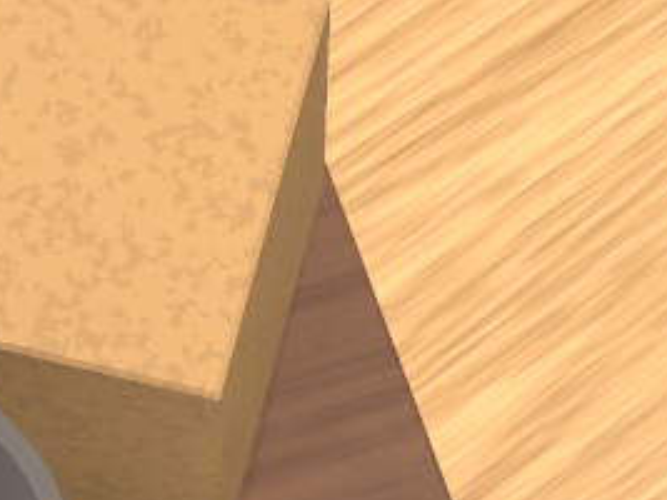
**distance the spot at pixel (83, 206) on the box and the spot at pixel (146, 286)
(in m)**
around 0.015 m

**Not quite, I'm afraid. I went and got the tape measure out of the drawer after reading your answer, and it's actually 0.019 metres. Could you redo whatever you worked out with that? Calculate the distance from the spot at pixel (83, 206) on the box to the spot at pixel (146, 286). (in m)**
0.019 m

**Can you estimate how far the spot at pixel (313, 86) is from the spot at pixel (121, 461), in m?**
around 0.077 m

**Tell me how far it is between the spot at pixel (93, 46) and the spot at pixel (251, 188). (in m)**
around 0.04 m

